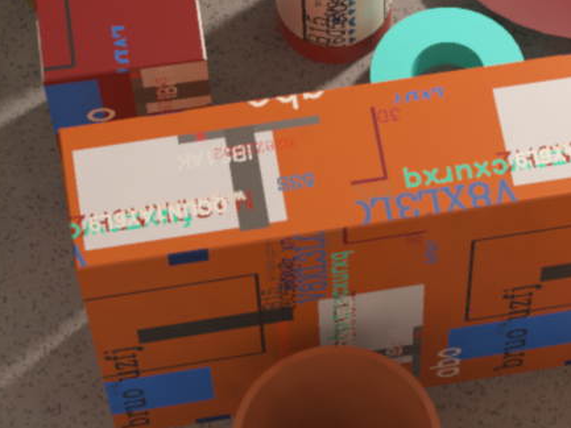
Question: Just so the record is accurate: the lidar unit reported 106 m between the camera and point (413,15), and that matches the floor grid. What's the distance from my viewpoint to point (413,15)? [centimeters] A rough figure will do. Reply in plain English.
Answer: I think there's been a mix-up: it looks like 106 cm, not 106 m.

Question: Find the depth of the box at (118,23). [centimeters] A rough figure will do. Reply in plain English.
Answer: Somewhere near 94 cm.

